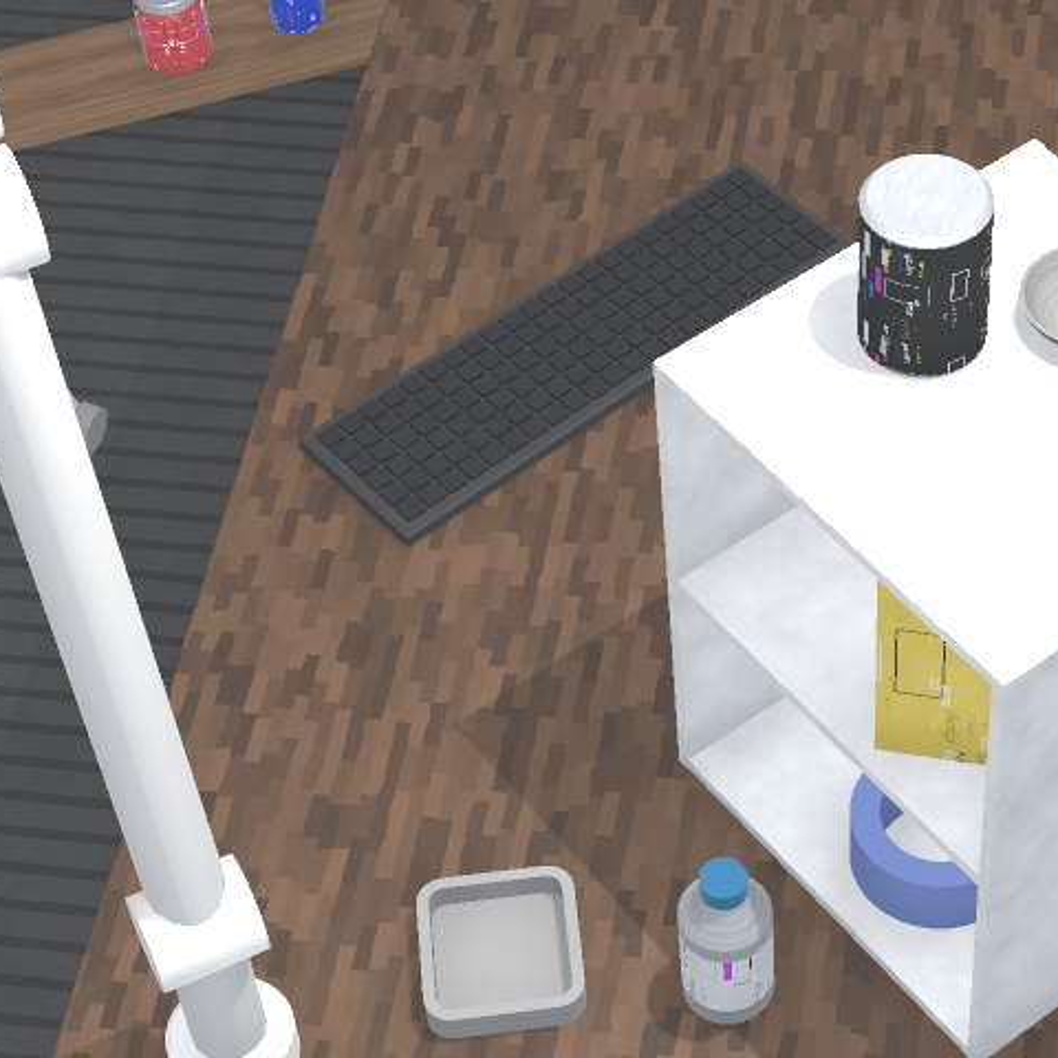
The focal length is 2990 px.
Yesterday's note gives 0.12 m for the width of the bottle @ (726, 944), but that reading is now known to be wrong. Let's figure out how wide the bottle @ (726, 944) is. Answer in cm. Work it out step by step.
Depth ≈ 181.4 cm
Edges: (679, 941), (772, 941)
Span in the image = 772 − 679 = 93 px
True span = depth × span in the image ÷ focal length = 181.4 × 93 ÷ 2990 = 5.6 cm
